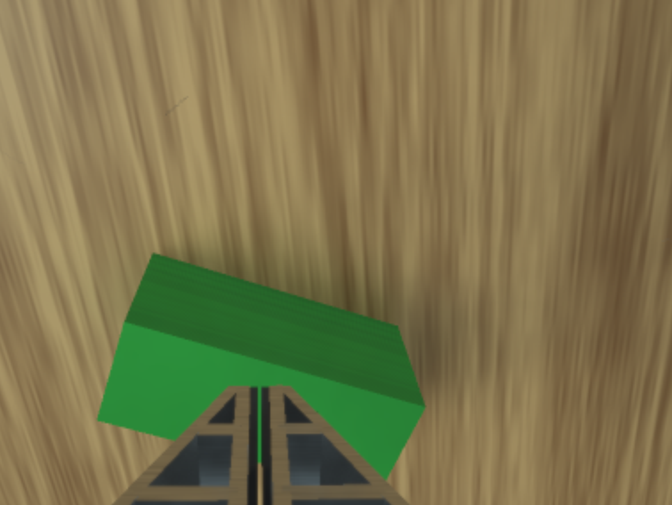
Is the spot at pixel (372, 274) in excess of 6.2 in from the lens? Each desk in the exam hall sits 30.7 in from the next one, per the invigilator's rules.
Yes.
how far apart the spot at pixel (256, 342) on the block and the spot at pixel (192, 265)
1.6 in.
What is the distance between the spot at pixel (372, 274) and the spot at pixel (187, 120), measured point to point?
3.1 in.
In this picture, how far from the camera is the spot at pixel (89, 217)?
7.6 in.
